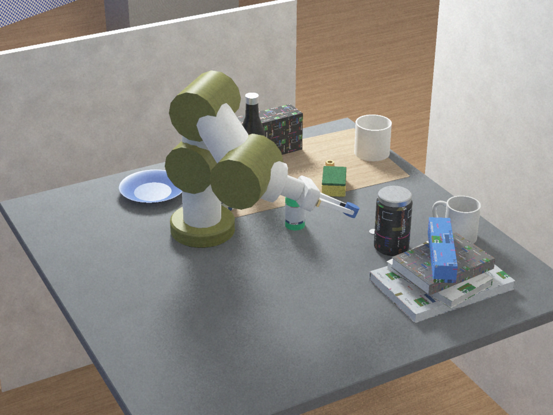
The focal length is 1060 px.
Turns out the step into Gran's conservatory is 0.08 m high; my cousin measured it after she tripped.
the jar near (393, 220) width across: 0.08 m.
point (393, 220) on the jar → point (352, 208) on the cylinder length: 0.11 m.
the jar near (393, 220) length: 0.15 m.
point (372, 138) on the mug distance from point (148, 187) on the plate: 0.56 m.
